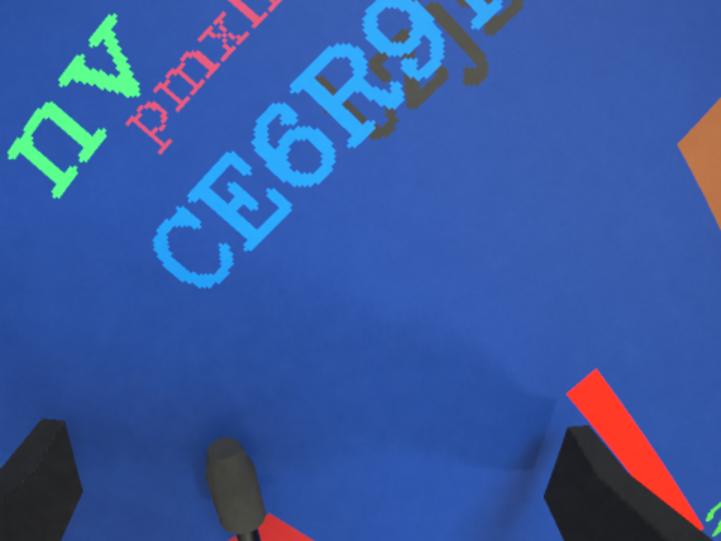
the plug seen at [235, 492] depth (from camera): 10.8 cm
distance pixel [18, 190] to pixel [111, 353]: 3.8 cm
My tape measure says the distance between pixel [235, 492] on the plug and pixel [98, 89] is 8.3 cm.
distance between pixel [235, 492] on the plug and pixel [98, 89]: 8.3 cm
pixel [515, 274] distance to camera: 10.7 cm
